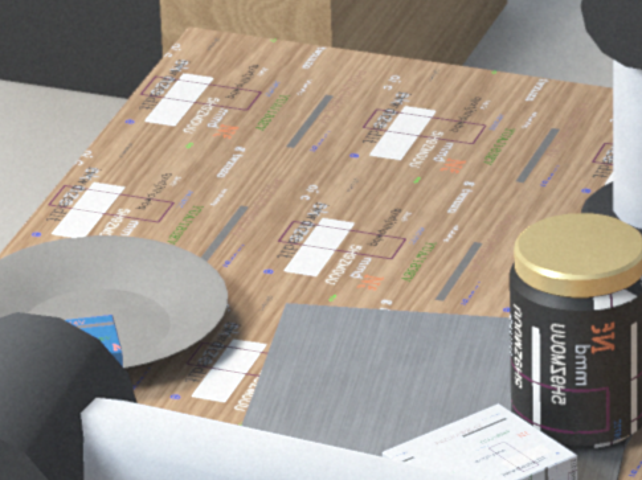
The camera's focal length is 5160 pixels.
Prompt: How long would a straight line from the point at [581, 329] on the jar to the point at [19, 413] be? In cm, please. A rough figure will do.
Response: Around 77 cm.

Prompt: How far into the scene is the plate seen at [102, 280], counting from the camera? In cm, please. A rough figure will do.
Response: That's 312 cm.

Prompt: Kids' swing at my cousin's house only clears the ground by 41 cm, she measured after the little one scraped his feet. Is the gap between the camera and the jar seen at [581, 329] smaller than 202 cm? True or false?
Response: False.

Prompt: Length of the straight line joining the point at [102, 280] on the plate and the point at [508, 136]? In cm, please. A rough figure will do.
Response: That's roughly 31 cm.

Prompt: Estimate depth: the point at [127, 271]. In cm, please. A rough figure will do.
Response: Estimated at 312 cm.

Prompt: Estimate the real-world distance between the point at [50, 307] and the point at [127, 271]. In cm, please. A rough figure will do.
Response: 5 cm

